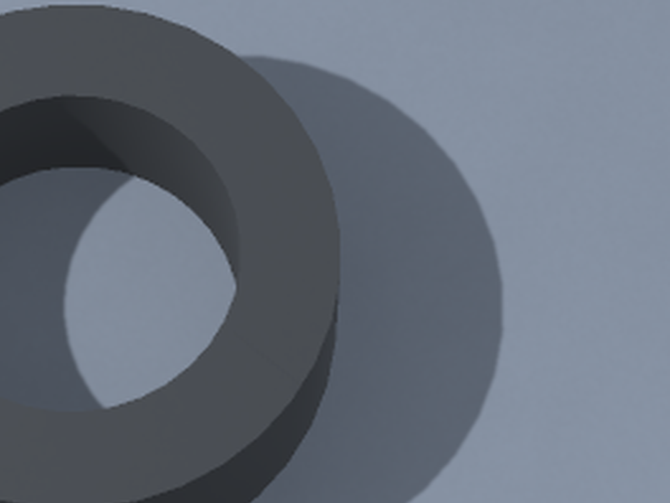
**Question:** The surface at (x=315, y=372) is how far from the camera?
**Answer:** Looks like 47 centimetres.

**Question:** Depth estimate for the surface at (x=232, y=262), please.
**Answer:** The camera is 48.7 centimetres from the surface at (x=232, y=262).

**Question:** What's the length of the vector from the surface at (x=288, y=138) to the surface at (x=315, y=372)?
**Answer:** My estimate is 2.3 centimetres.

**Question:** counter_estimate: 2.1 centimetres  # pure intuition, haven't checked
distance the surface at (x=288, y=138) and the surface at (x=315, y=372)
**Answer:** It's about 2.3 centimetres.

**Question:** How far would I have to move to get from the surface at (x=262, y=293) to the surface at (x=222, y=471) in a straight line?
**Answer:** Roughly 1.8 centimetres in a straight line.

